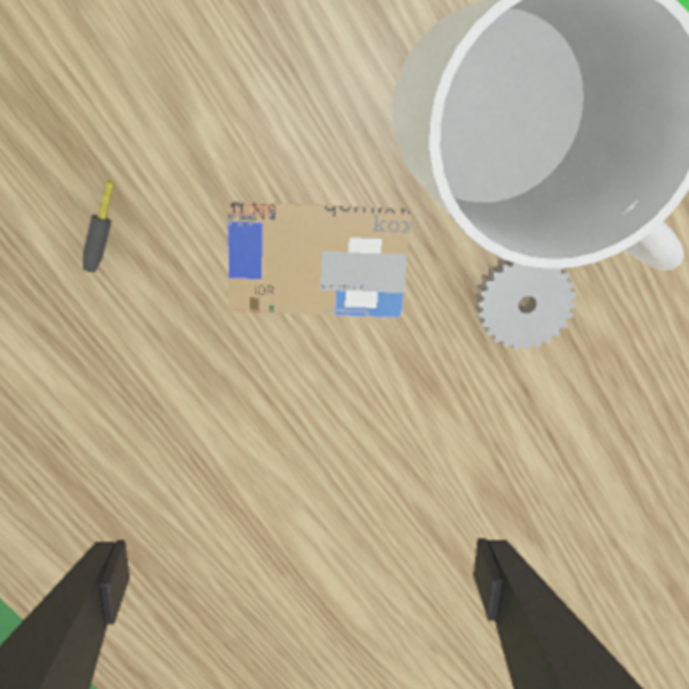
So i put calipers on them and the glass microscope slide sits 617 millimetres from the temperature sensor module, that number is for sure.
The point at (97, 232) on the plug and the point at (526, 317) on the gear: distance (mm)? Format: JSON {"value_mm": 206}
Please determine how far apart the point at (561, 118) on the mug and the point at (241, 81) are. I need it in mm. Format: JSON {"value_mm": 143}
